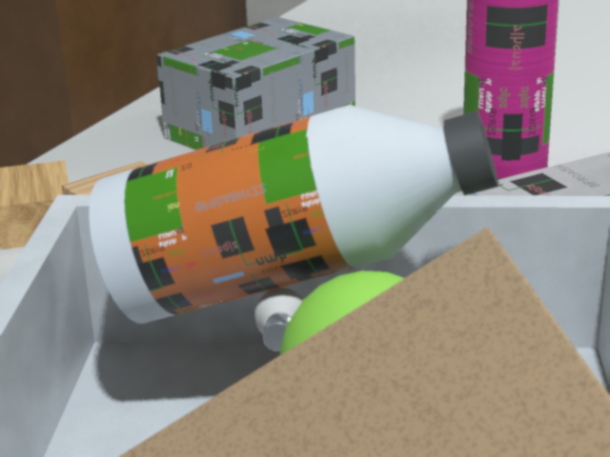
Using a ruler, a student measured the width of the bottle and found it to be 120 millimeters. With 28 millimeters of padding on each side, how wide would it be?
Going by the figure you gave, it's 176 millimeters.
